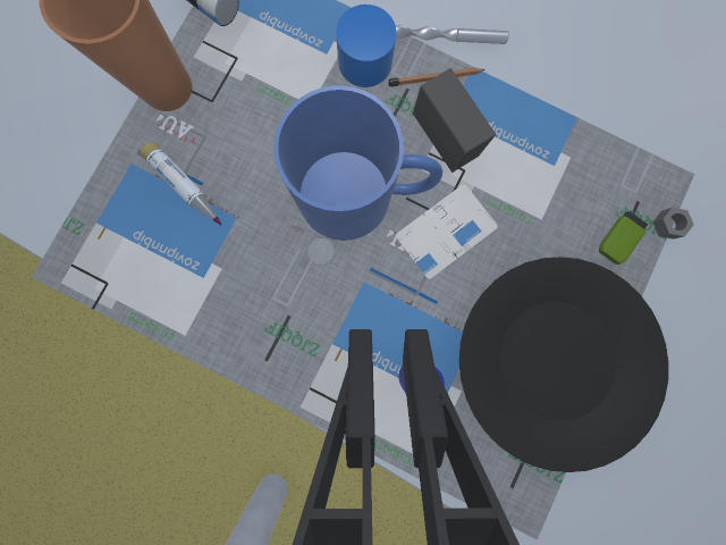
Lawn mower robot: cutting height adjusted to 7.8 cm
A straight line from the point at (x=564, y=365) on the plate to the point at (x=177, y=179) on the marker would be 39.6 cm long.
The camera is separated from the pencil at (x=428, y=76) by 38.3 cm.
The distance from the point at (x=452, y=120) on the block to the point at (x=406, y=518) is 121.5 cm.
